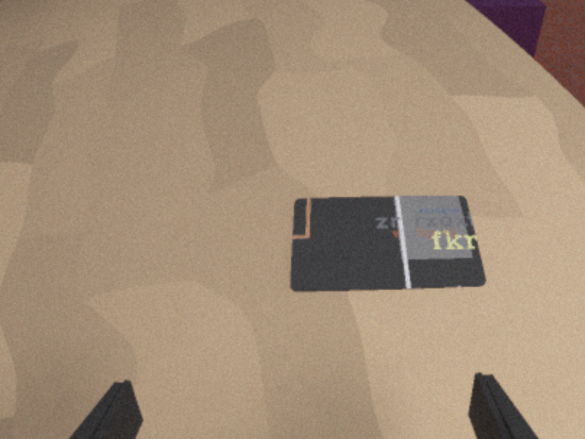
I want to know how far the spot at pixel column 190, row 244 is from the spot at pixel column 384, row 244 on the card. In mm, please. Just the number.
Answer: 91
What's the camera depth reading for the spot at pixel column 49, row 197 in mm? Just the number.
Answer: 258
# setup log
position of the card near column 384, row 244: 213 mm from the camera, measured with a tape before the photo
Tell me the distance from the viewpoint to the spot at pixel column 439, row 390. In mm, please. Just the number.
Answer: 166
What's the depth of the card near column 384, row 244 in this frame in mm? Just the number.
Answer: 213
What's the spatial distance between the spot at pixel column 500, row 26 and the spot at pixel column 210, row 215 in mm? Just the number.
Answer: 1573
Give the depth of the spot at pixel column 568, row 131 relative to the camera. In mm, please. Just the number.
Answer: 258
